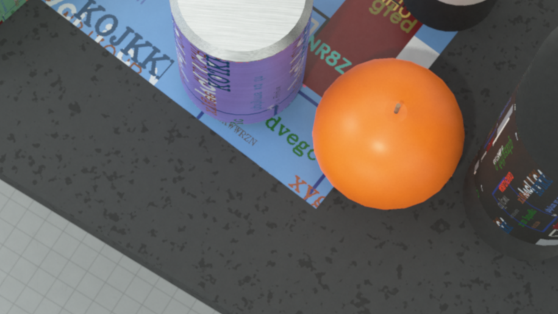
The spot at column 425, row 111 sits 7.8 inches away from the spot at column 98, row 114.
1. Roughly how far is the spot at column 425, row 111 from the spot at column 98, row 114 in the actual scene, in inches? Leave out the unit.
7.8
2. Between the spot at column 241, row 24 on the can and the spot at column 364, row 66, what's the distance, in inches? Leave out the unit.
3.2
